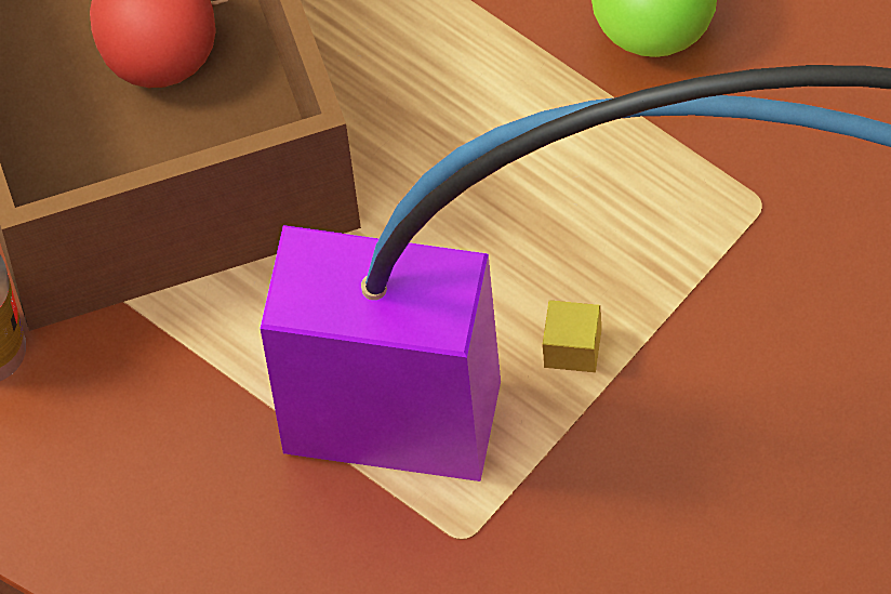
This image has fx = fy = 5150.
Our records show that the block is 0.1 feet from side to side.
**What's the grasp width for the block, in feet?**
0.1 feet

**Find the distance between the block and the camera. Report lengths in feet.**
9.3 feet

